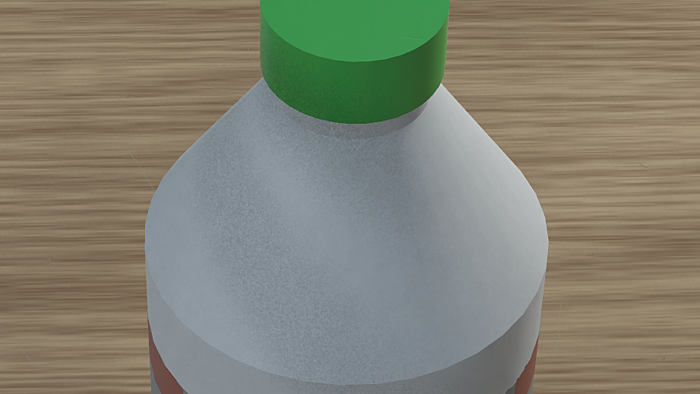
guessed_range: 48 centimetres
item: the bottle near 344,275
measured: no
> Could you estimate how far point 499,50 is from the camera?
~64.5 centimetres
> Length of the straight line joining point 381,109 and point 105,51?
~26.4 centimetres
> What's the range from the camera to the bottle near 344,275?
~39.7 centimetres
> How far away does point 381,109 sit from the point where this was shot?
~38.6 centimetres
